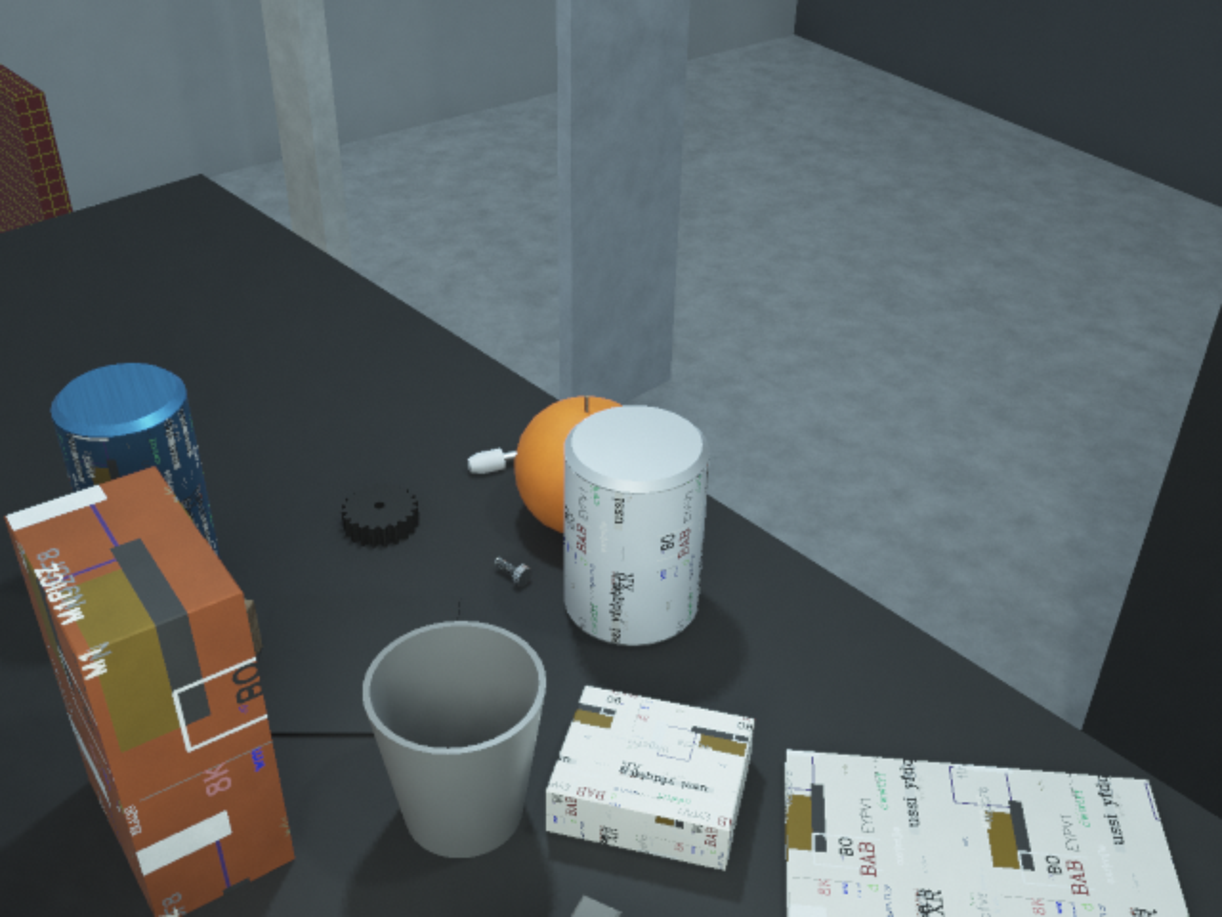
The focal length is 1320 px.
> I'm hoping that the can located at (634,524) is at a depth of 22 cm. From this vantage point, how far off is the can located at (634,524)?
About 65 cm from the camera.
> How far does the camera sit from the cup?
The camera is 61.6 cm from the cup.
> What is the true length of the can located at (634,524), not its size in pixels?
Probably 12.6 cm.
